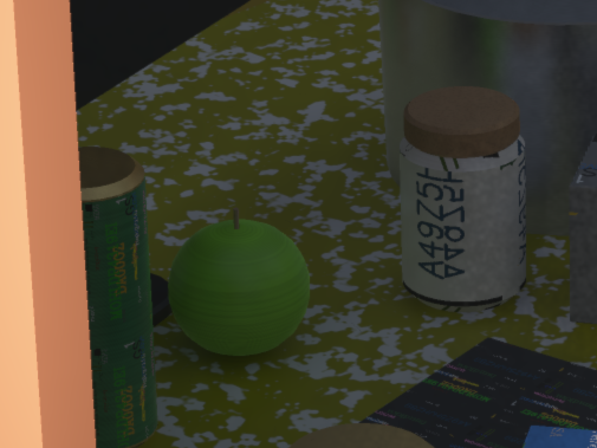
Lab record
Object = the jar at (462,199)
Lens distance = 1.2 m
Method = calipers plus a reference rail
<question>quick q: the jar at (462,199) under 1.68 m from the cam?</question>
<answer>Yes.</answer>
